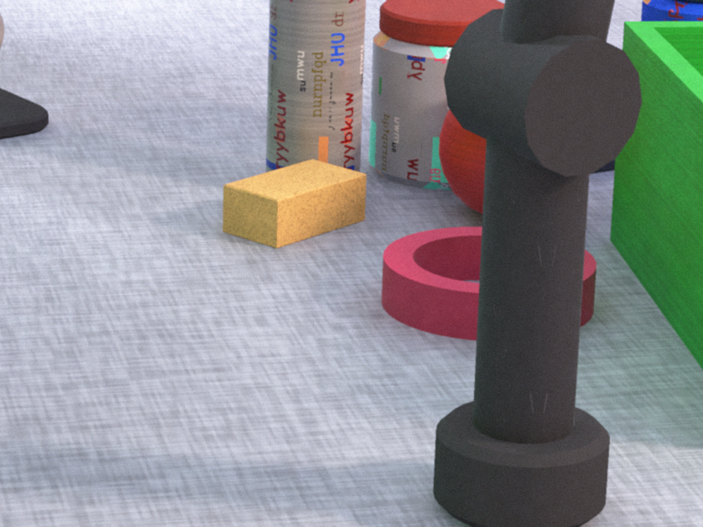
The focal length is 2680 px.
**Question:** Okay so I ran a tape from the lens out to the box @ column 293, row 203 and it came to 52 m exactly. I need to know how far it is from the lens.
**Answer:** It looks closer to 1.405 m, so I'd double-check that 52 m.

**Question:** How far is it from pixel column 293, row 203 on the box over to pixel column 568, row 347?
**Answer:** 0.37 m

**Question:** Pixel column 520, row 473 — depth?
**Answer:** 1.054 m

